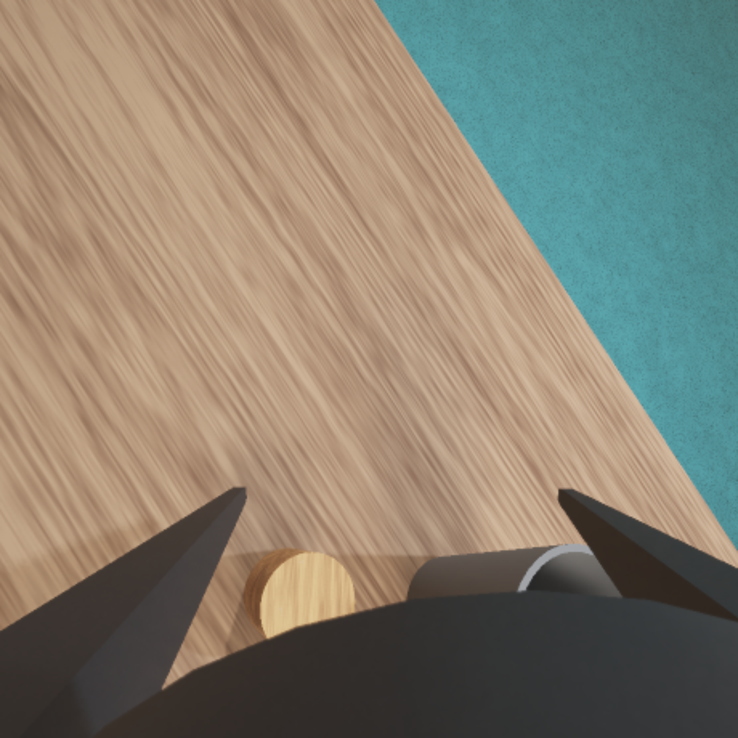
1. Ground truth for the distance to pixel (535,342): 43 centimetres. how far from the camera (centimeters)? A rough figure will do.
43 centimetres
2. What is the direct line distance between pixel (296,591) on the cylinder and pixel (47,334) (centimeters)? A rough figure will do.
20 centimetres
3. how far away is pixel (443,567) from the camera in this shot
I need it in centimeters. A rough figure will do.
30 centimetres
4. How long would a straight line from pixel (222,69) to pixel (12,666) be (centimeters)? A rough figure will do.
42 centimetres
